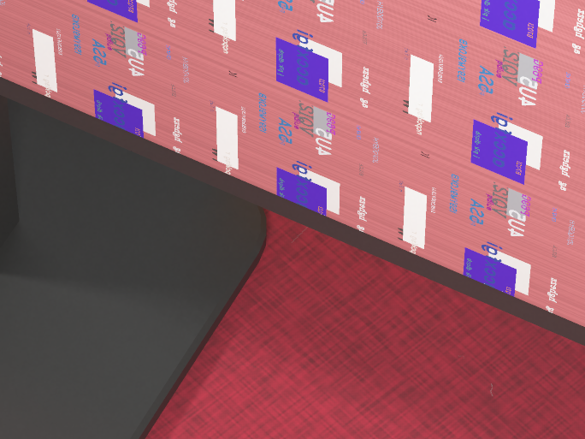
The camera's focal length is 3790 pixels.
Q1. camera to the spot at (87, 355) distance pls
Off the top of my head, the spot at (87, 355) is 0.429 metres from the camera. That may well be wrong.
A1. 1.337 metres

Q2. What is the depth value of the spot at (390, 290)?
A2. 1.366 metres

